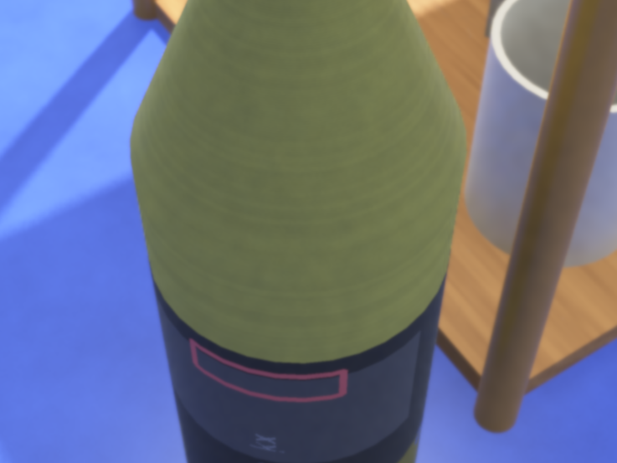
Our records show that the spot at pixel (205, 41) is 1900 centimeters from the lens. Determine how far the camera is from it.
1900 centimeters can't be right. It looks like about 21.8 centimeters.
